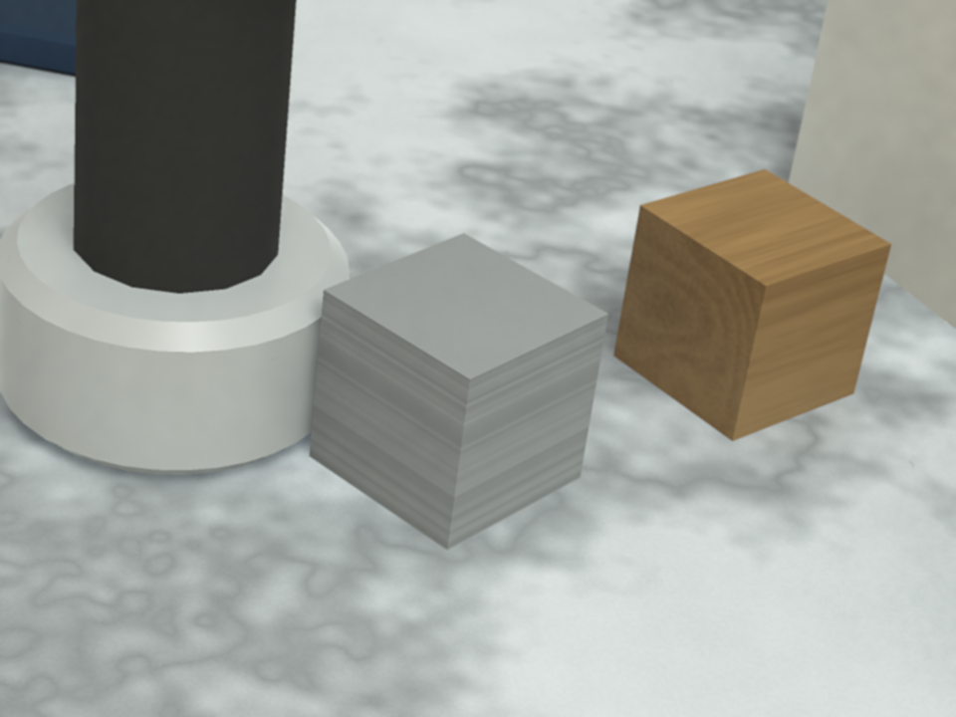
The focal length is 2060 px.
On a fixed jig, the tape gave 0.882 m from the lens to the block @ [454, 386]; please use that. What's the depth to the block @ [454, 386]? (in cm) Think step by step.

Distance from the camera ~ 88.2 cm, as given
There's nothing to calculate: the depth is 88.2 cm.
